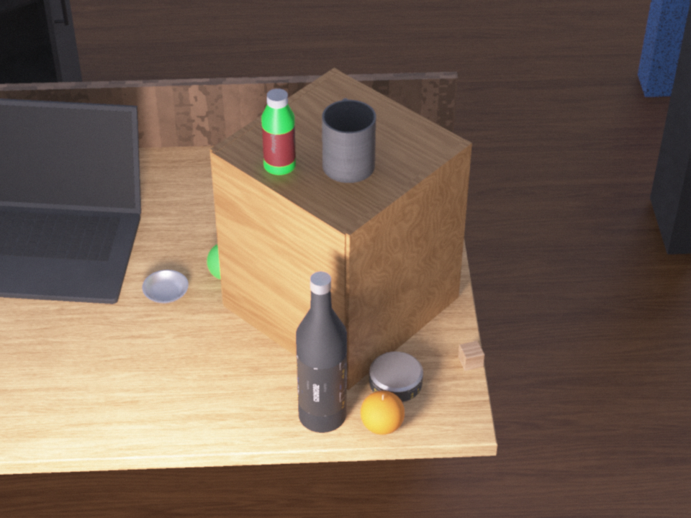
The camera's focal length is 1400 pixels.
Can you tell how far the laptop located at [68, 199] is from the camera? 2.53 m
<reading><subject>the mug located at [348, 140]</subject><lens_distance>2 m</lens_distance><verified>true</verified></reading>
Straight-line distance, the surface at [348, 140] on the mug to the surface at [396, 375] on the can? 0.4 m
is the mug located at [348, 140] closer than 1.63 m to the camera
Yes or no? no
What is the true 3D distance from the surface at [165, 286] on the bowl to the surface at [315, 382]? 0.42 m
